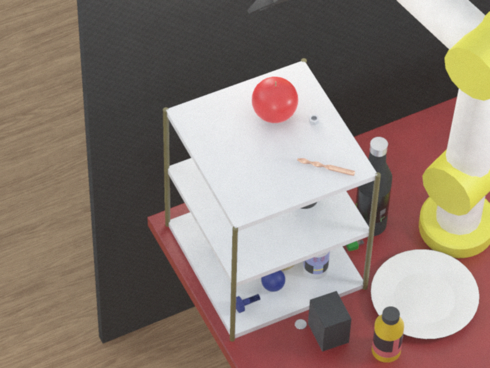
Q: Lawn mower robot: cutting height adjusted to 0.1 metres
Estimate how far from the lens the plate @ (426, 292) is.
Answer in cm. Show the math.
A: Actual size: about 18.8 cm
Endpoints: (384, 262), (467, 324)
Size in the image = sqrt((467 - 384)^2 + (324 - 262)^2) = 104 px
Focal length: about 2110 px
Depth = focal length * actual size / size in the image = 2110 * 18.8 / 104 = 381.4 cm
